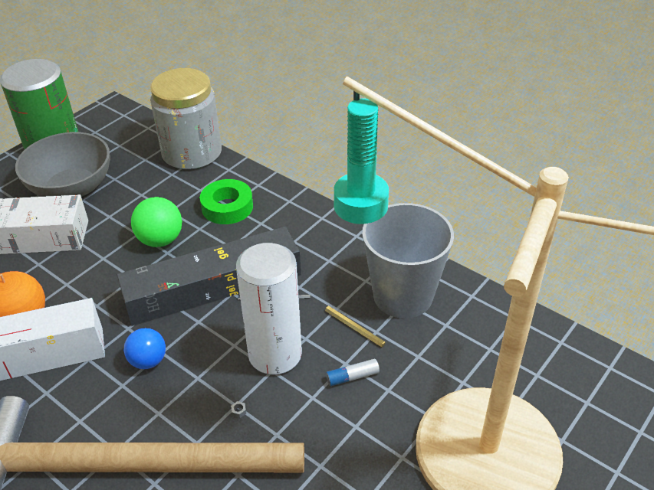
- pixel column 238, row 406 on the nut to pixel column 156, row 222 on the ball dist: 24 centimetres
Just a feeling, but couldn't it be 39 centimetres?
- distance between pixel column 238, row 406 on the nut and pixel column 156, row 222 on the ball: 24 centimetres
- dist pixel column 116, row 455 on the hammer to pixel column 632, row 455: 45.1 centimetres
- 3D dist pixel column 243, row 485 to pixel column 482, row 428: 21.2 centimetres
